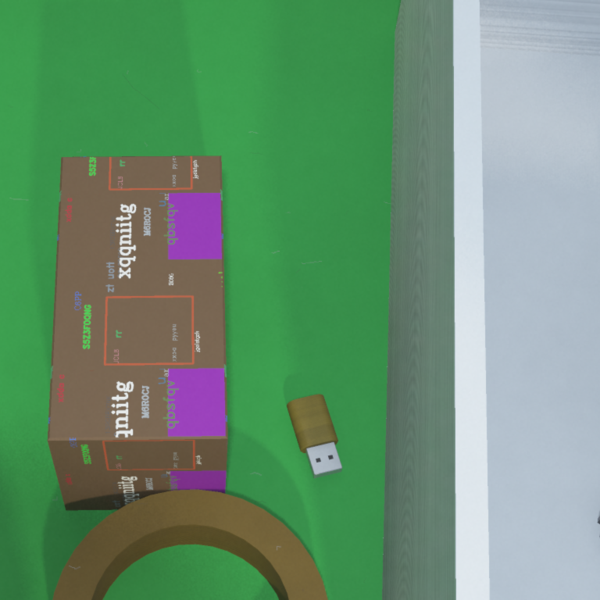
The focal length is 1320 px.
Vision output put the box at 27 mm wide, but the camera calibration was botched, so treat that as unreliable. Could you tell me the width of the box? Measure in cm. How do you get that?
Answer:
Depth ≈ 48.9 cm
Endpoints: (52, 333), (225, 332)
Apparent size = √((225 - 52)² + (333 - 332)²) = 173 px
Real size = depth × apparent size / focal length = 48.9 × 173 / 1320 = 6.4 cm
